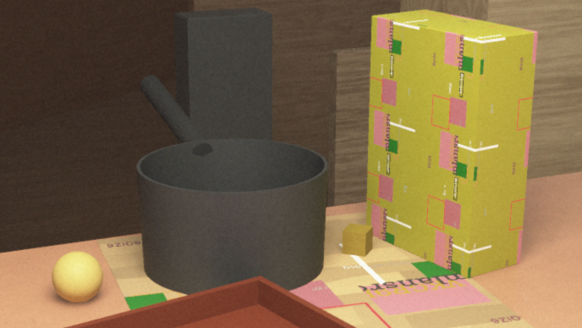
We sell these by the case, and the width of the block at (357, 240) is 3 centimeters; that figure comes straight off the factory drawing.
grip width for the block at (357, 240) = 3 centimeters
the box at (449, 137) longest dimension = 24 centimeters
